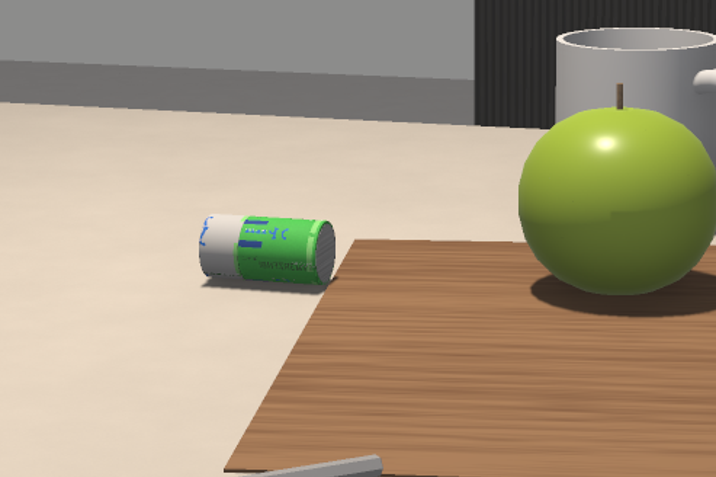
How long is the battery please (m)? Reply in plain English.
Around 0.054 m long.
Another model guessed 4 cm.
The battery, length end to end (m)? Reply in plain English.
About 0.054 m, I think.
